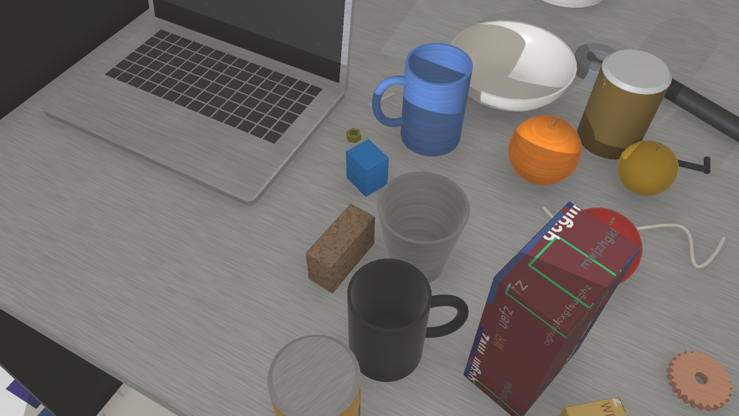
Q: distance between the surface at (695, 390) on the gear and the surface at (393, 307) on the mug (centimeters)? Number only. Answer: 27.8
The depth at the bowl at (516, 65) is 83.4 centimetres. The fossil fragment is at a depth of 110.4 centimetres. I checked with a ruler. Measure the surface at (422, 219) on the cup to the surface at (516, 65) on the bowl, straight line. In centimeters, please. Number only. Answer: 31.9
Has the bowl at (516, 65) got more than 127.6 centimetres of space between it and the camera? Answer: No.
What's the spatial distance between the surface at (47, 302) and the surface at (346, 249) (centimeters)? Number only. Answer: 30
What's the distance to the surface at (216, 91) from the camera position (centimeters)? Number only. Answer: 78.3
